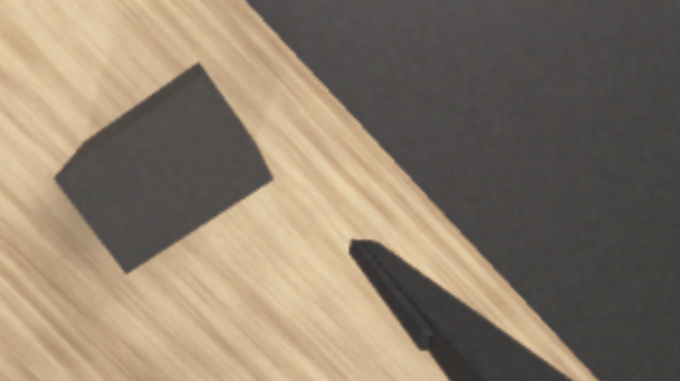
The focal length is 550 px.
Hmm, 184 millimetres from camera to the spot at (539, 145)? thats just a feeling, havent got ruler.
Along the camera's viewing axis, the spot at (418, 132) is 218 millimetres out.
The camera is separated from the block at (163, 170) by 150 millimetres.
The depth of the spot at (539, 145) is 231 millimetres.
